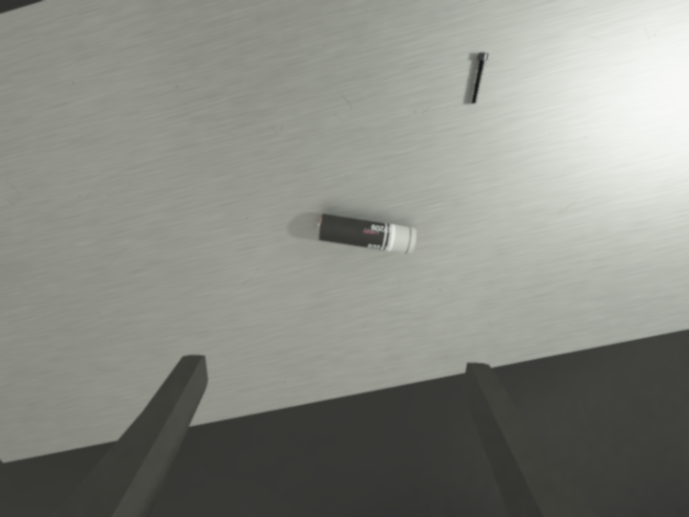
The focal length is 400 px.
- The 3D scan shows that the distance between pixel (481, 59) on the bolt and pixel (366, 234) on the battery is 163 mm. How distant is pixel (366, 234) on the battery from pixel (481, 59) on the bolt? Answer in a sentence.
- I get 163 mm.
